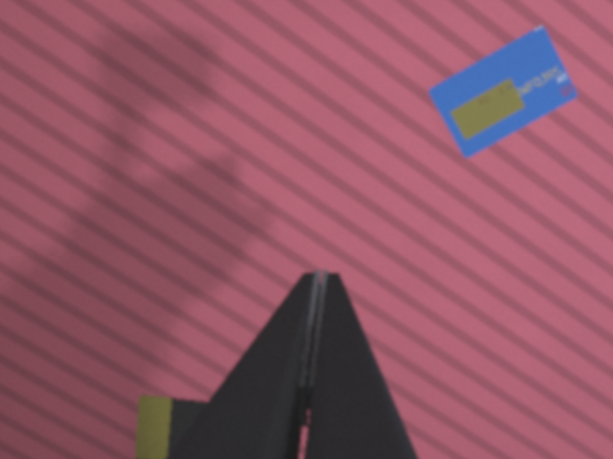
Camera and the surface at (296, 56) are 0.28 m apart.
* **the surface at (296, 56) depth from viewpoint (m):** 0.28
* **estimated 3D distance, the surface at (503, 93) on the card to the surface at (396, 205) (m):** 0.08
